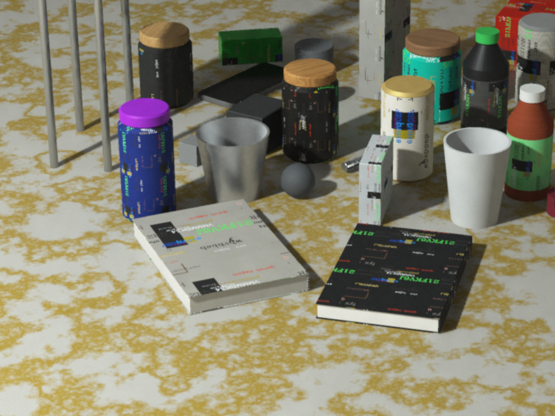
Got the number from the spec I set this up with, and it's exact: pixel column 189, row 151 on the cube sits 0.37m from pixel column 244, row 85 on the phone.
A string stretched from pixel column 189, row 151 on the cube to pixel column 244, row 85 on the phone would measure 0.37m.
